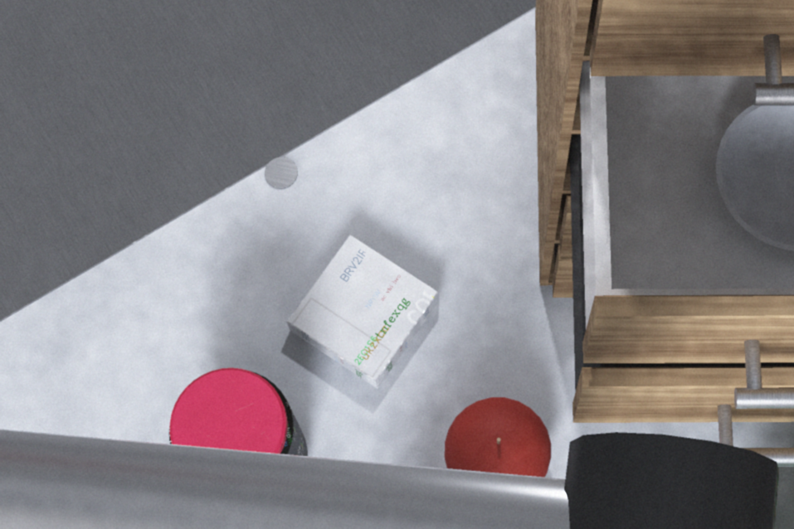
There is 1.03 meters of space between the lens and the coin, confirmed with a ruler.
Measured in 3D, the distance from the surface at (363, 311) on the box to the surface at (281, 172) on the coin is 0.1 meters.
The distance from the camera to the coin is 1.03 meters.
